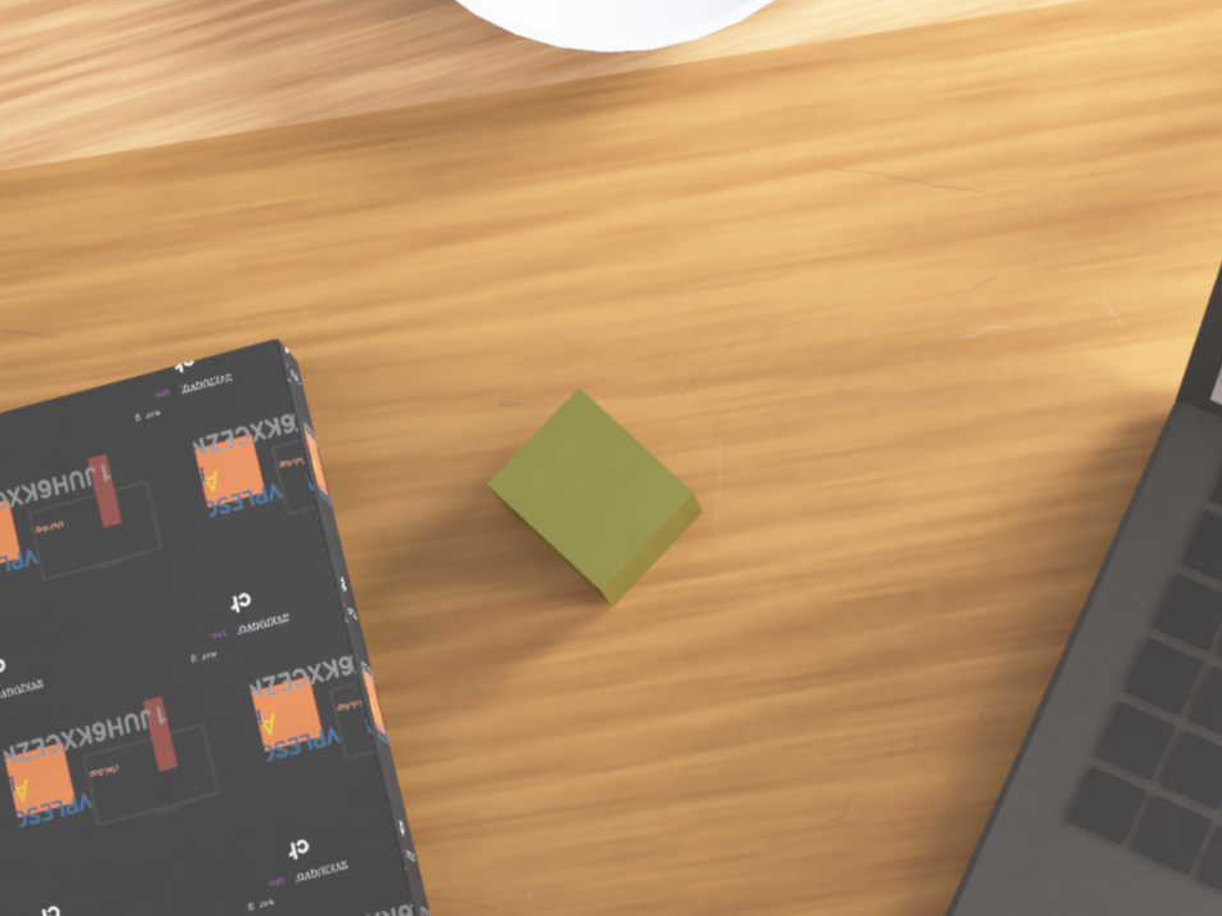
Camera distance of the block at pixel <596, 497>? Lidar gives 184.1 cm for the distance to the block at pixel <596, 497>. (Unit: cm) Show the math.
Distance = 184.1 cm (from the question)
No estimate is needed, so the answer is 184.1 cm.
